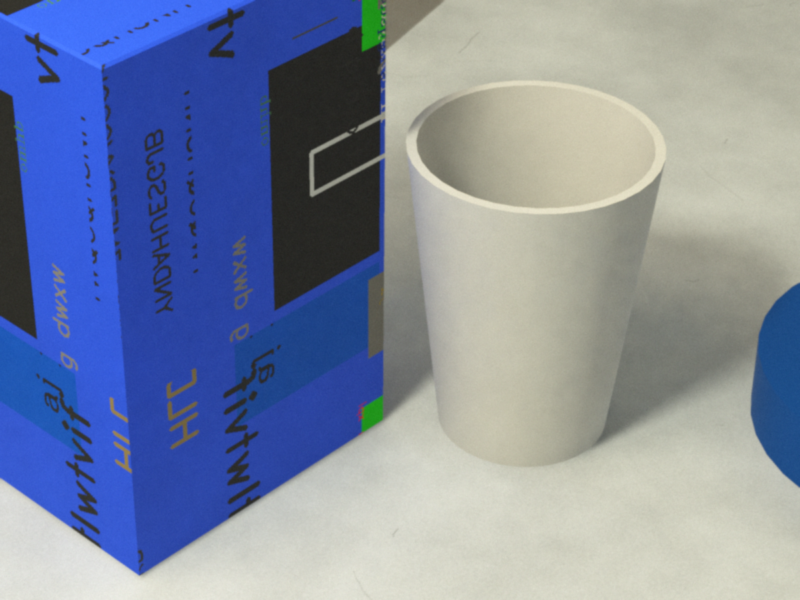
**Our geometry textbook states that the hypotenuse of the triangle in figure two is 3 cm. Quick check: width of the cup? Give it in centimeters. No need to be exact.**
~7 cm

